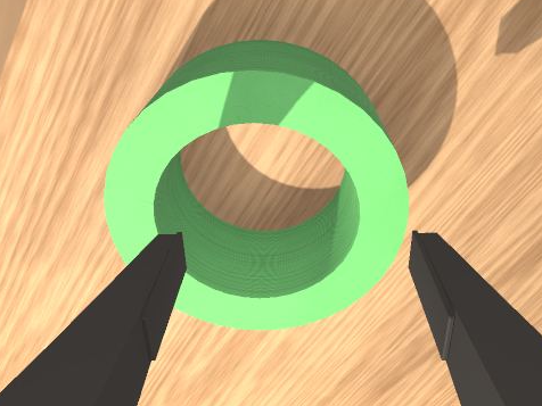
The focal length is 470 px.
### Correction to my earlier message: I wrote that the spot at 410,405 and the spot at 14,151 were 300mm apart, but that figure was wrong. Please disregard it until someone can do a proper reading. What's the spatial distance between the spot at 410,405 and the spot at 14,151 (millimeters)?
Roughly 266mm in a straight line.

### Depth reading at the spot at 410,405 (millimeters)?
Roughly 298mm from the viewpoint.

